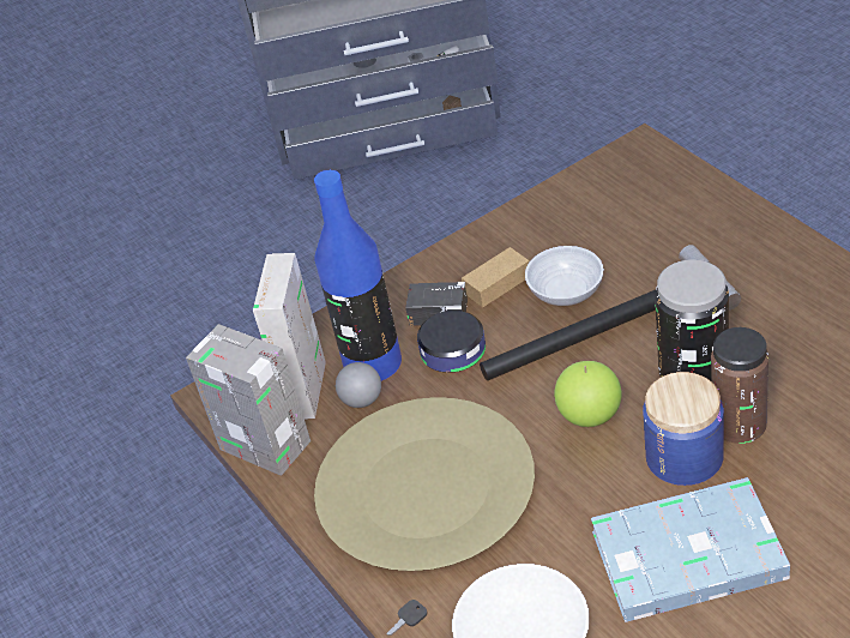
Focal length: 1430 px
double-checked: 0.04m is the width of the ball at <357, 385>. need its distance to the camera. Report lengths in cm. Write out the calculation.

True span = 4.0 cm (given)
Opposite edges: (336, 384), (380, 384)
Span in the image = 380 - 336 = 44 px
Depth = focal length · true span / span in the image = 1430 · 4.0 / 44 = 130.0 cm
